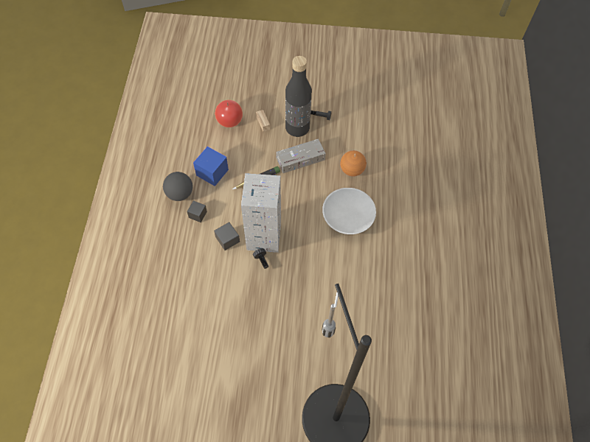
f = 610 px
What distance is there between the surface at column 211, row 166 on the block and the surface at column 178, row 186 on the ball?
I'd say 9.1 cm.

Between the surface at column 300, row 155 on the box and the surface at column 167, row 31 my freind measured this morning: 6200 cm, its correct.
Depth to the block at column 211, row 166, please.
The depth is 138.6 cm.

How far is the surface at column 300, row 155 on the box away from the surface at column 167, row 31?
It looks closer to 55.3 cm, so I'd double-check that 6200 cm.

